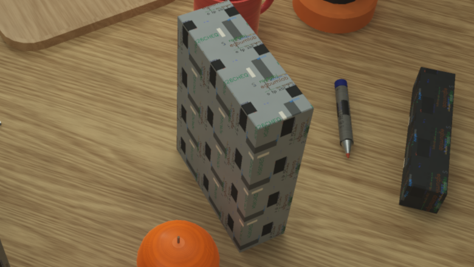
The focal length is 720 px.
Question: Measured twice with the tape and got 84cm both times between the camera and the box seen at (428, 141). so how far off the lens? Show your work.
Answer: Distance from the camera ≈ 84.0 cm (from the question)
Answer: 84.0 cm
